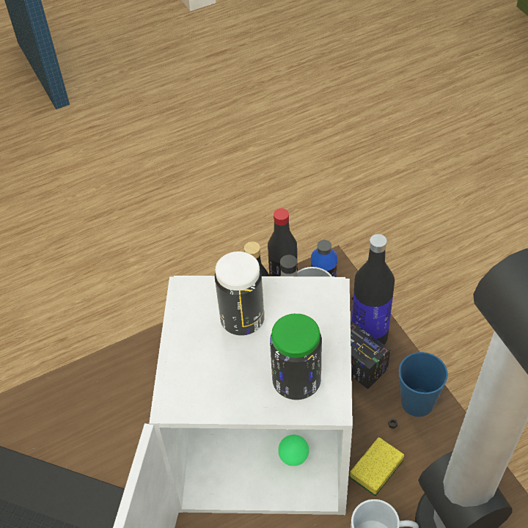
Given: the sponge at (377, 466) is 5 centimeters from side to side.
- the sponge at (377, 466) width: 5 centimeters
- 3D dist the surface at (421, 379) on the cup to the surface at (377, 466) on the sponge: 16 centimeters
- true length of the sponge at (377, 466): 8 centimeters
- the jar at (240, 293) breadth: 6 centimeters
